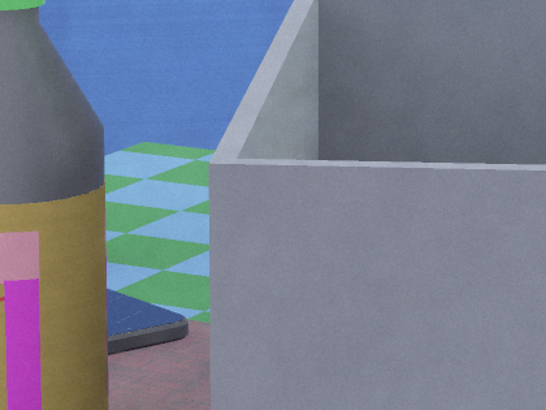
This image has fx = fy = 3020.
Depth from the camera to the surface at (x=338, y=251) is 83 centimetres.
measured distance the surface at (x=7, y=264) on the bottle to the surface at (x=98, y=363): 5 centimetres
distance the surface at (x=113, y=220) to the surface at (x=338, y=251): 65 centimetres
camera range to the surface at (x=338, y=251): 83 centimetres
